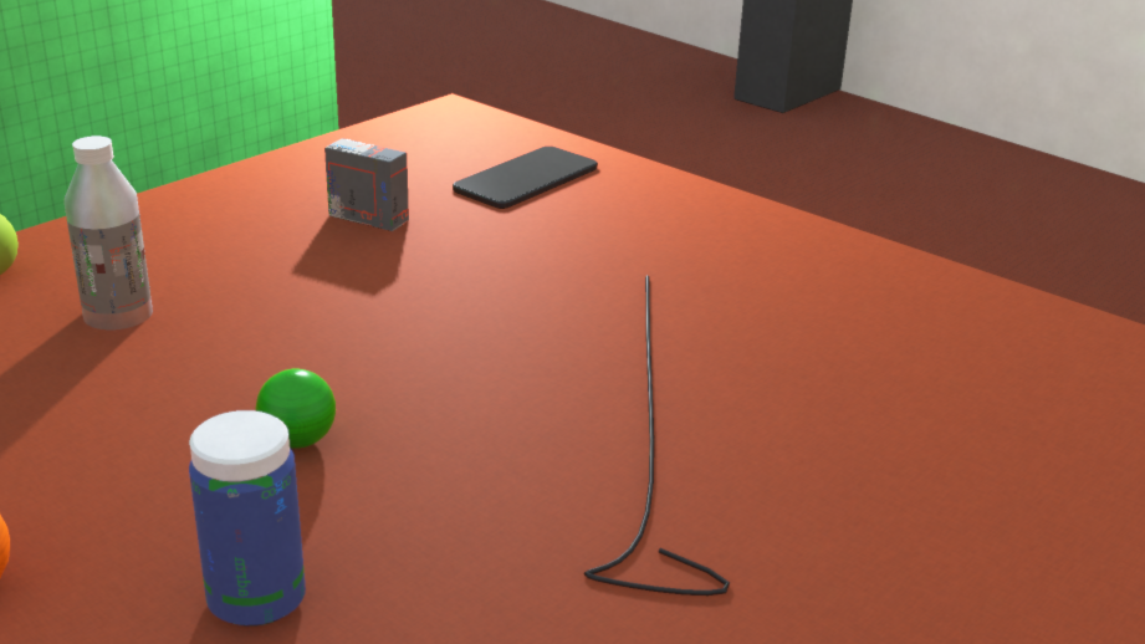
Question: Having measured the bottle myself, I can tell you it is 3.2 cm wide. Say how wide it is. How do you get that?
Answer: Physical size = 3.2 cm (from the question)
So the width is 3.2 cm.
